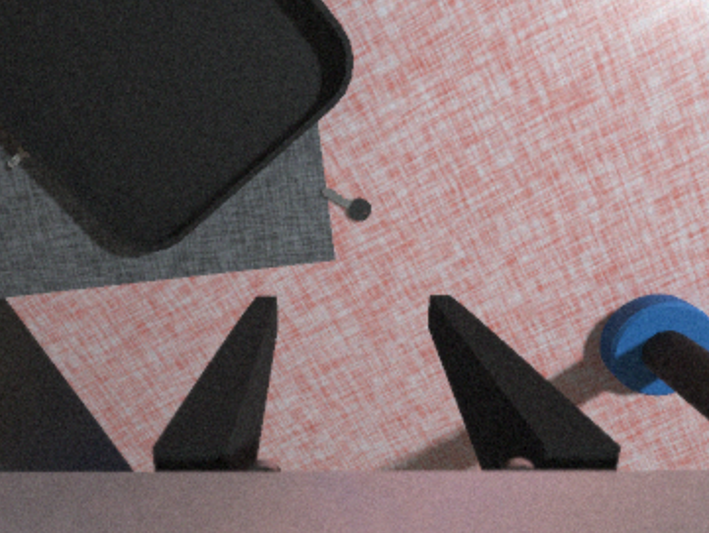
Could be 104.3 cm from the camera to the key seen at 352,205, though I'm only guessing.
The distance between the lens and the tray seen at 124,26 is 34.8 cm.
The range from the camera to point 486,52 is 37 cm.
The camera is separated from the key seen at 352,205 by 40.3 cm.
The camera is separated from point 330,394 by 46.6 cm.
